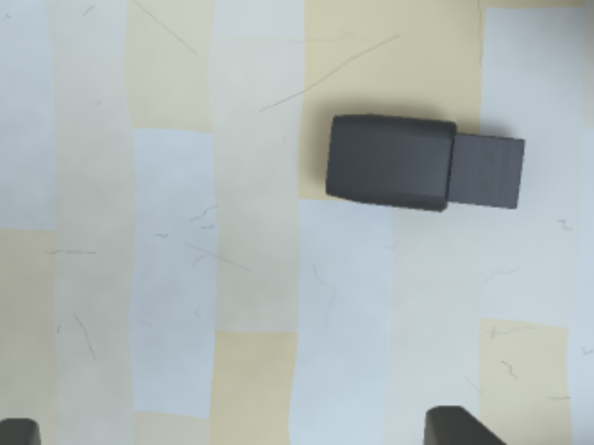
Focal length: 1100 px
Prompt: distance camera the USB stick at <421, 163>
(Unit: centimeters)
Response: About 19 cm.

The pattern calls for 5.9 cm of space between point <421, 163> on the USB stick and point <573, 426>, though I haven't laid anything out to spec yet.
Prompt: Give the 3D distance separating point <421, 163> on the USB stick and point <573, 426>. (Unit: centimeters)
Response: About 5.5 cm.

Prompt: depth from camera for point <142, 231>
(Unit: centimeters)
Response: About 21.4 cm.

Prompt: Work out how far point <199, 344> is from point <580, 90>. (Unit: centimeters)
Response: About 8.5 cm.

